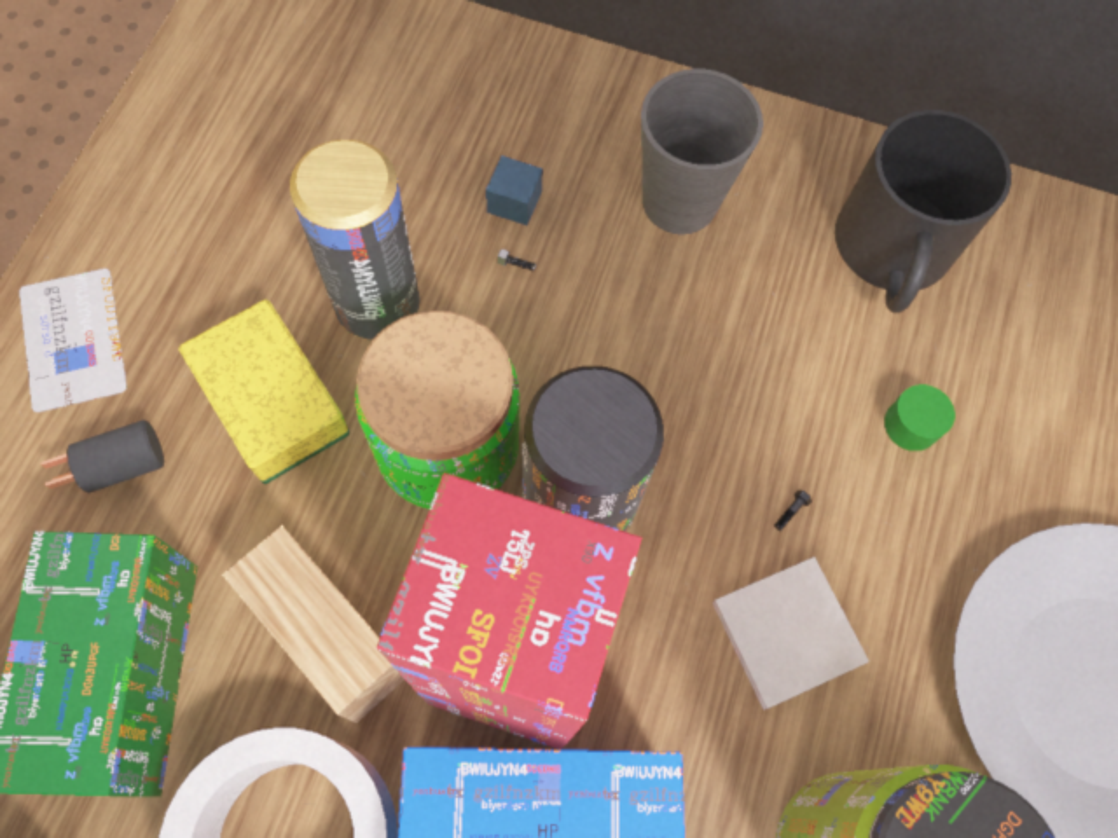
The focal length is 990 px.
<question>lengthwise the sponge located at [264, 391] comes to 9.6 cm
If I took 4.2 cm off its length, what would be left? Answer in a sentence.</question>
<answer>Going by the figure you gave, it's 5.4 cm.</answer>
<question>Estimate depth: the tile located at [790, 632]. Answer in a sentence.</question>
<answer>The camera is 55.2 cm from the tile located at [790, 632].</answer>
